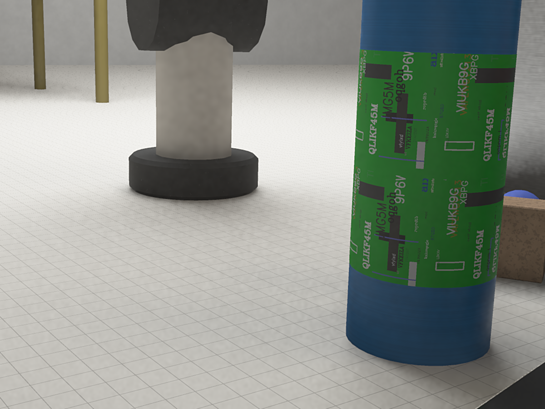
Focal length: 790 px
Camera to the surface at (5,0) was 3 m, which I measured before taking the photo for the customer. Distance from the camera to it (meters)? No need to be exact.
3
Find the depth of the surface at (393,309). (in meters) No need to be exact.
0.38
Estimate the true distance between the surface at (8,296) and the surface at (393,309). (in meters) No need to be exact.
0.23
